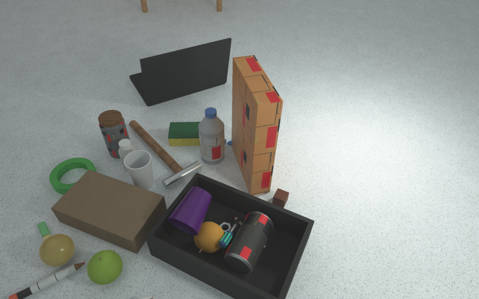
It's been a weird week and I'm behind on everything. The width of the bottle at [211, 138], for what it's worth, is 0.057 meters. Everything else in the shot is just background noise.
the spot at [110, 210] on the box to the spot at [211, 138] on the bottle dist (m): 0.257
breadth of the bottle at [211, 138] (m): 0.057
